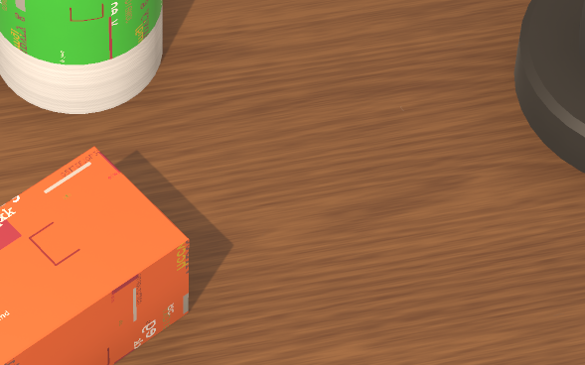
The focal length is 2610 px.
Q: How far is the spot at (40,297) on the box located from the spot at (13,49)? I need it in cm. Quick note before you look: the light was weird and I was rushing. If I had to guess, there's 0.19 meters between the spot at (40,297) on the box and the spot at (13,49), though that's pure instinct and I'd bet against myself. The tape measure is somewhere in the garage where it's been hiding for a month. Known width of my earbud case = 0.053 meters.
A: 17.1
